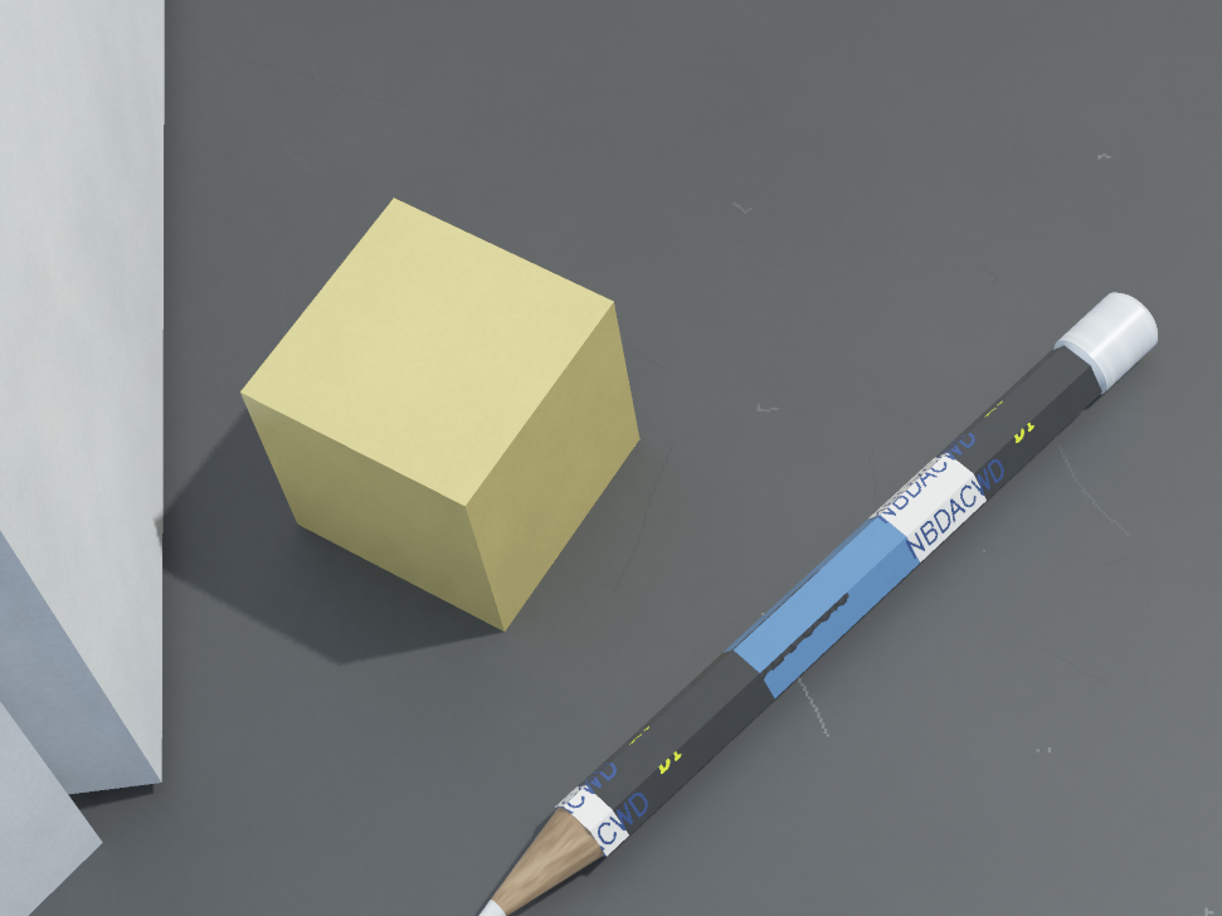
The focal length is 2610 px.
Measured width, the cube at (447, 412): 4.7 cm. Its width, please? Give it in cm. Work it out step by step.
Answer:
Actual span ~ 4.7 cm (from the question)
Answer: 4.7 cm
